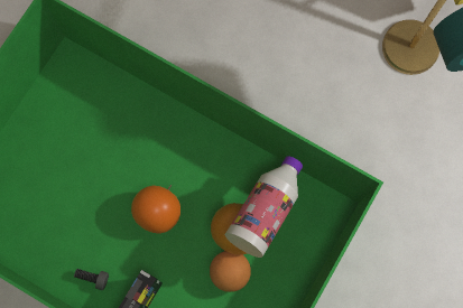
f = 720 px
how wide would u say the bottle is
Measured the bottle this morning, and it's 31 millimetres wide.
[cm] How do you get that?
True span ≈ 3.1 cm (as stated)
No estimate is needed, so the answer is 3.1 cm.
